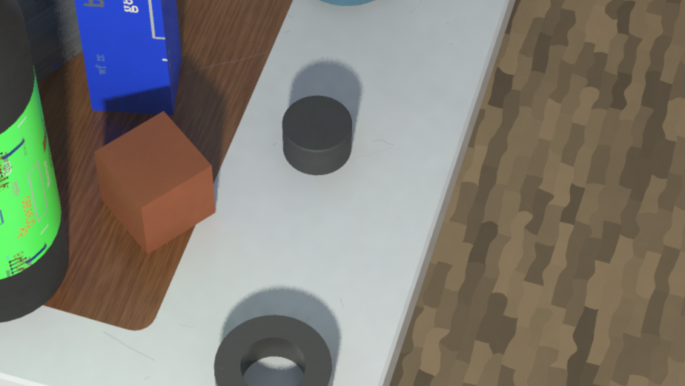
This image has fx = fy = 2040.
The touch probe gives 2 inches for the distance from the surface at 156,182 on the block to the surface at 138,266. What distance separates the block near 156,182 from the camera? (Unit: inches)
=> 41
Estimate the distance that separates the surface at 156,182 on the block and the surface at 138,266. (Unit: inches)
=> 2
